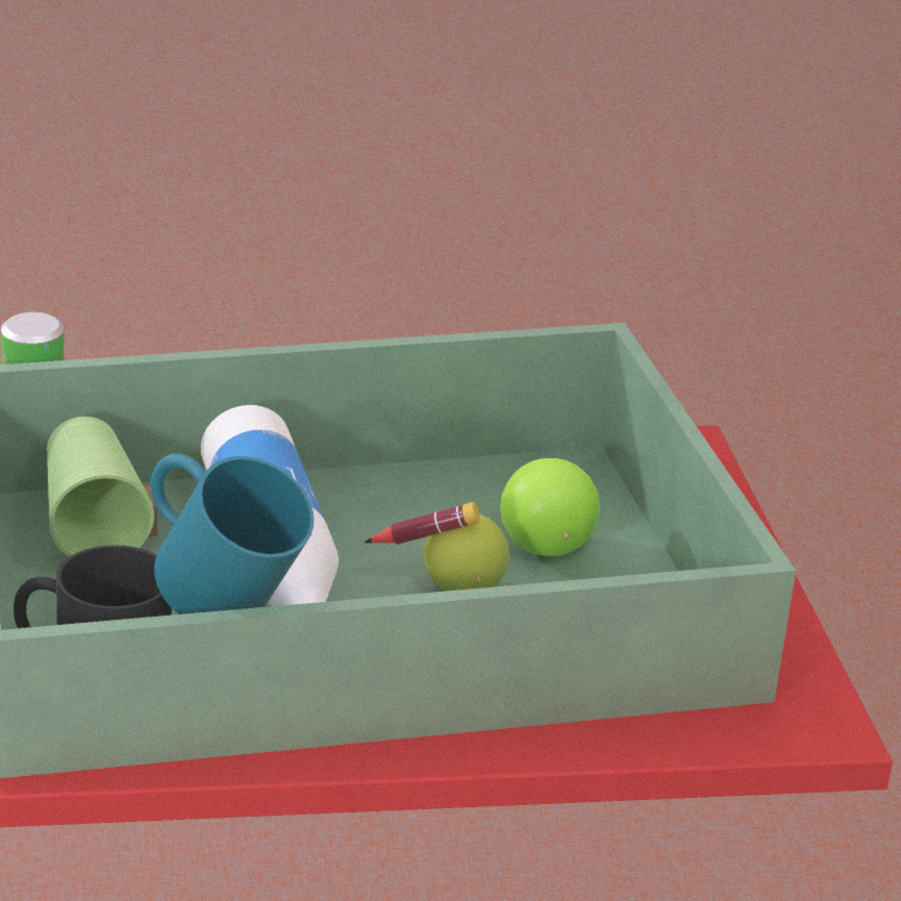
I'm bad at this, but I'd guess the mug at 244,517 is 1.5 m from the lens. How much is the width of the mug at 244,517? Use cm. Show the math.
Distance ~ 182.1 cm
Edges: (169, 534), (313, 527)
Apparent span = sqrt((313 - 169)**2 + (534 - 527)**2) = 144 px
Focal length ~ 2530 px
True span = distance * apparent span / focal length = 182.1 * 144 / 2530 = 10.4 cm
